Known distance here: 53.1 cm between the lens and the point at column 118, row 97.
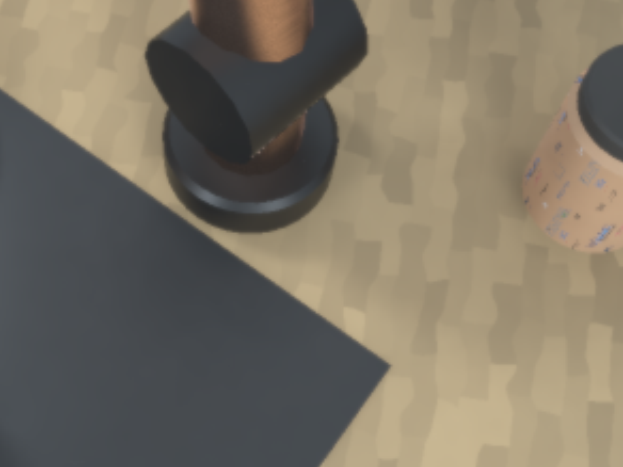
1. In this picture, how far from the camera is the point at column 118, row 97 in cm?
That's 53.1 cm.
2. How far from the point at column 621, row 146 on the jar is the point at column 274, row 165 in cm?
I get 14.6 cm.
